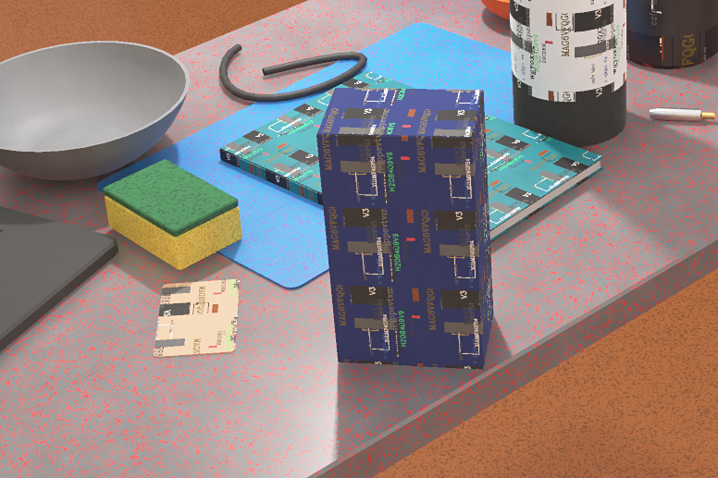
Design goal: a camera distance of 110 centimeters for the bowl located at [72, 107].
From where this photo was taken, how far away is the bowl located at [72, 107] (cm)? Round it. 144
